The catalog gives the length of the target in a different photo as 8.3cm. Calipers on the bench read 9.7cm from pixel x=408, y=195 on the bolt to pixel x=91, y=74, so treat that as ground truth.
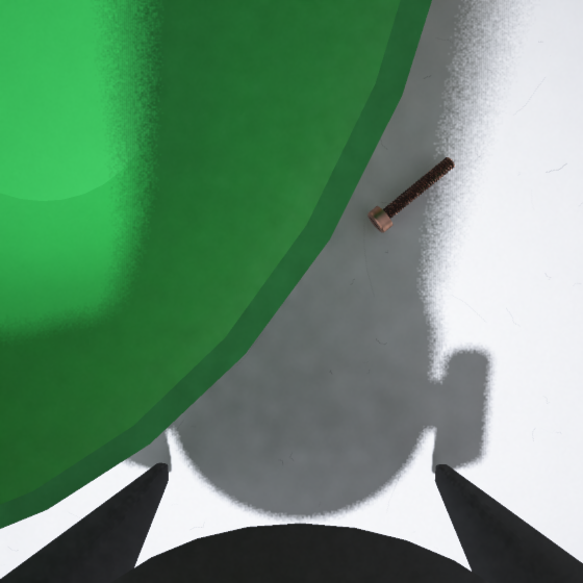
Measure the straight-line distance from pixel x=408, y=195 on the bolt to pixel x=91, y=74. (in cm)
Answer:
9.7 centimeters.
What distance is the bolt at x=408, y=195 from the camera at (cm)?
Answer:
10.5 centimeters.
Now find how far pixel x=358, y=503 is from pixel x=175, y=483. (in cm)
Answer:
6.4 centimeters.
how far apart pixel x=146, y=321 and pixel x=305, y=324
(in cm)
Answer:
5.4 centimeters.
